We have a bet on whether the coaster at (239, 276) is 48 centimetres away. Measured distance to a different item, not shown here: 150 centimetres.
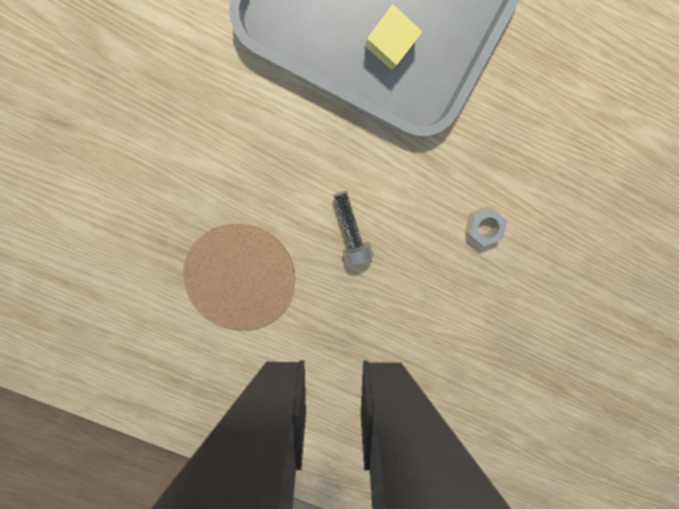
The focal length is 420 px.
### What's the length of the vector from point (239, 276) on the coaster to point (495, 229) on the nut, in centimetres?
20.7 centimetres

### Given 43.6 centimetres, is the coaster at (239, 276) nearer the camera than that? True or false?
True

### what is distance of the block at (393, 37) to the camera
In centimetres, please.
26.9 centimetres

